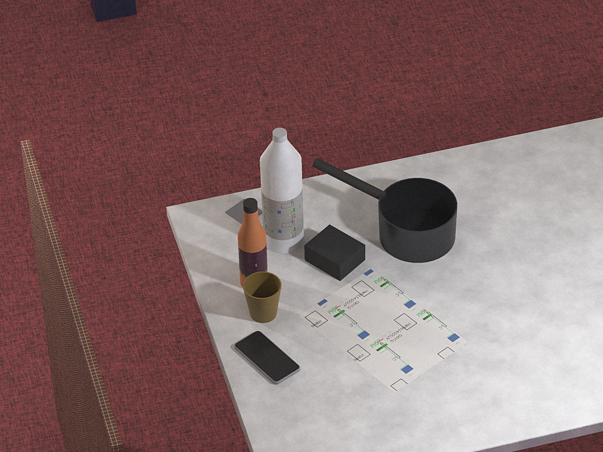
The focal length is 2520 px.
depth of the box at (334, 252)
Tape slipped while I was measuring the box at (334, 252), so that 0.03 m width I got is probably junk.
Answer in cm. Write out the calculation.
True size ≈ 11.4 cm
Endpoints: (312, 239), (357, 266)
Size in pixels = √((357 − 312)² + (266 − 239)²) = 52 px
Depth = focal length × true size ÷ size in pixels = 2520 × 11.4 ÷ 52 = 552.5 cm
